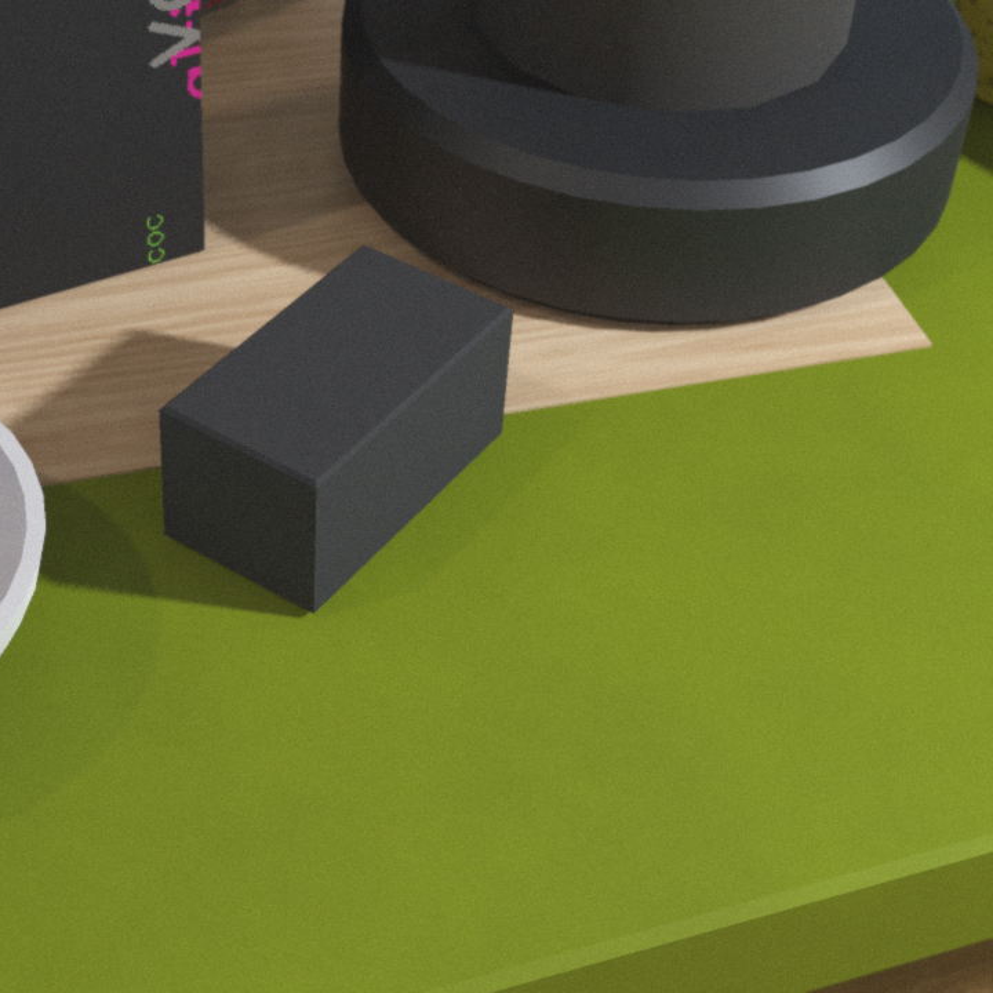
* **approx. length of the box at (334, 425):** 6.9 cm.
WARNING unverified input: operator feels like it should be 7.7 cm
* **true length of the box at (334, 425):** 6.9 cm.
